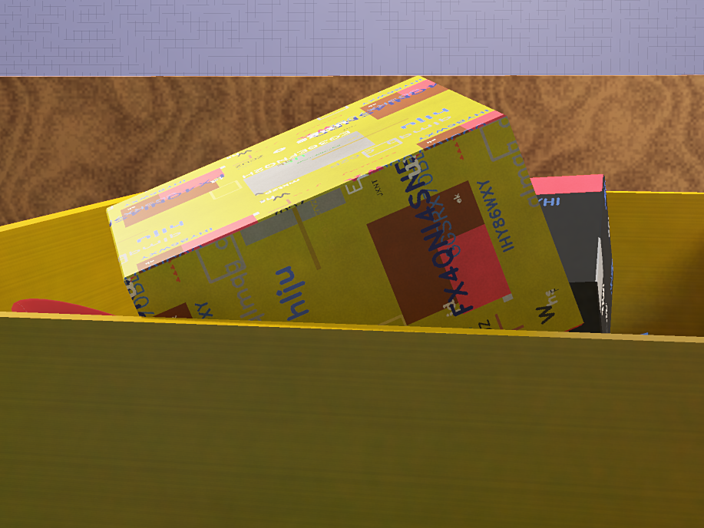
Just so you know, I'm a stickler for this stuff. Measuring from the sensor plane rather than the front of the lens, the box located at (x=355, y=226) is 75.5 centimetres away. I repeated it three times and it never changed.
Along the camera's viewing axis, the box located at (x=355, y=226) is 75.5 centimetres out.
